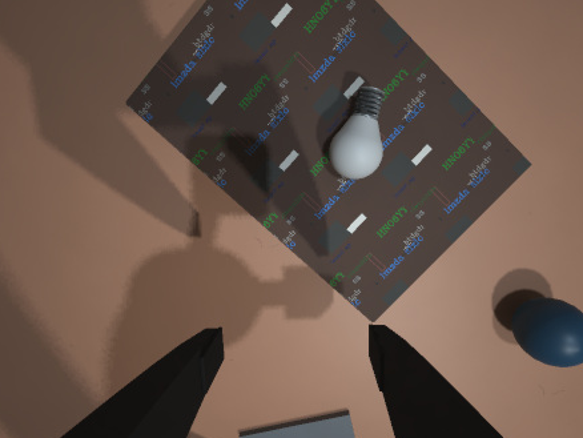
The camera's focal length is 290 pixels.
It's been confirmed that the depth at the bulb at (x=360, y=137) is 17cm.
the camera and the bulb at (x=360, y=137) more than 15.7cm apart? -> Yes.
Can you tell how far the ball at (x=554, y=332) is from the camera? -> About 19.2cm.
